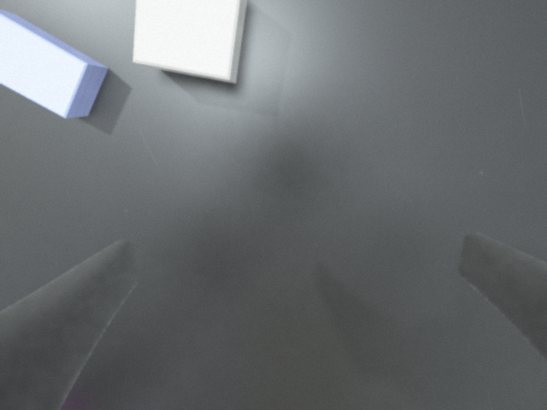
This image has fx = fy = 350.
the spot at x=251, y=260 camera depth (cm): 26
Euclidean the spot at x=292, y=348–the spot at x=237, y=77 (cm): 21
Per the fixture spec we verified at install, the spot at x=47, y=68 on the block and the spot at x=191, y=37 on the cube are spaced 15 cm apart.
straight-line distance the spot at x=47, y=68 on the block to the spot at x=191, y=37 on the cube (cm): 15
